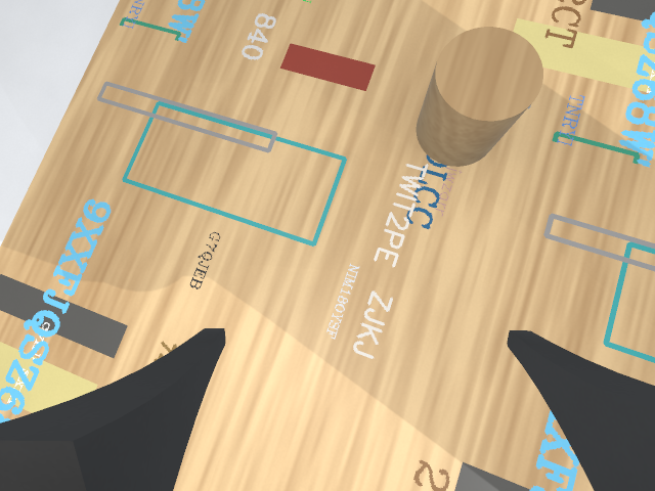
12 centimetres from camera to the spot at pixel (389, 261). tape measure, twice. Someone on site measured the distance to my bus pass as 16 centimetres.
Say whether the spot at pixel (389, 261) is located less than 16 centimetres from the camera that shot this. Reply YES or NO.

YES

